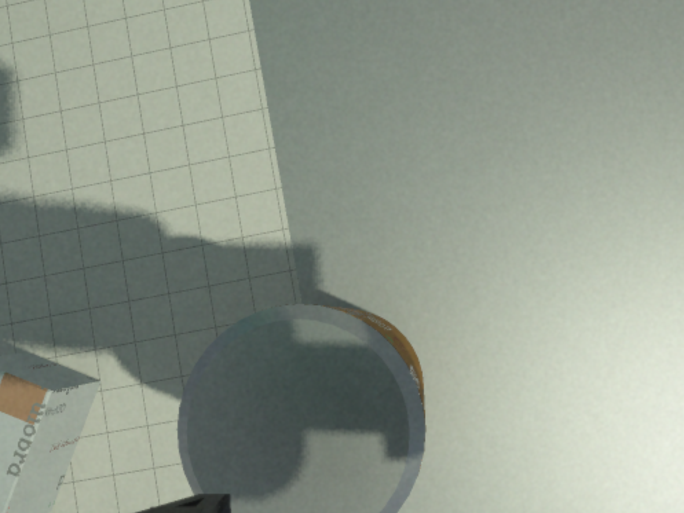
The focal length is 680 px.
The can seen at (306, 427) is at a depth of 174 mm.
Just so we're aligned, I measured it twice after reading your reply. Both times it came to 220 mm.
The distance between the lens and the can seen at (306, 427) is 220 mm.
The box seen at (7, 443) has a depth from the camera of 336 mm.
